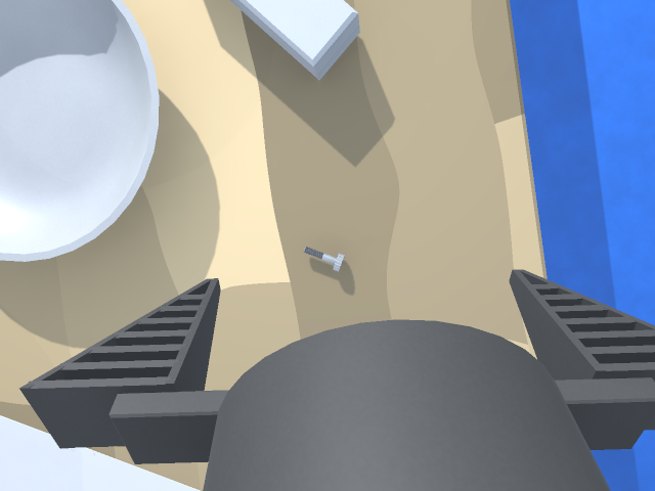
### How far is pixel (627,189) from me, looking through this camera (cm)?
74.7 centimeters

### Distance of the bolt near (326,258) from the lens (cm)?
18.5 centimeters

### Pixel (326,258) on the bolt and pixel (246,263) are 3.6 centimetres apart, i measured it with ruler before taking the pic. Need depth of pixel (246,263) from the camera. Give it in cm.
19.6 centimeters

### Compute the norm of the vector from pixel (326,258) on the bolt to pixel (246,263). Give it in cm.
3.6 centimeters

